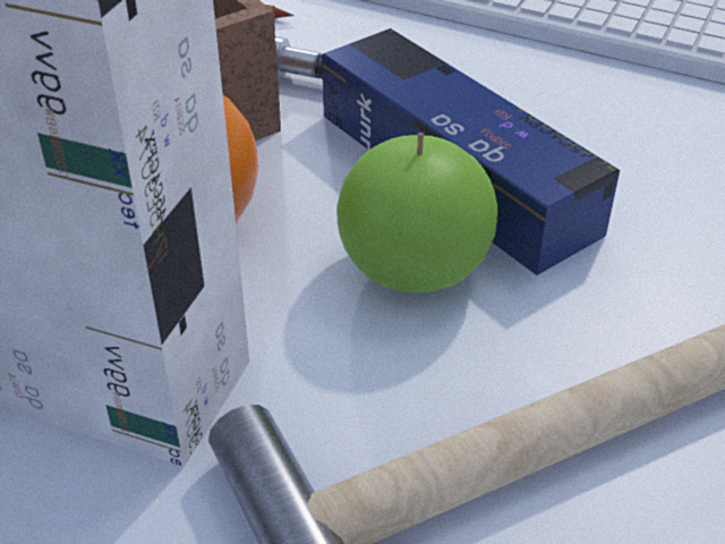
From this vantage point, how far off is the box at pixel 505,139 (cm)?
49.6 cm

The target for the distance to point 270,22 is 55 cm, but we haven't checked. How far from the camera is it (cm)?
52.9 cm

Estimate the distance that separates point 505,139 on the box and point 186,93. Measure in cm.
21.3 cm

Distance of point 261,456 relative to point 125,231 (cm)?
10.2 cm

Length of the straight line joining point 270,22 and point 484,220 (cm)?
17.2 cm

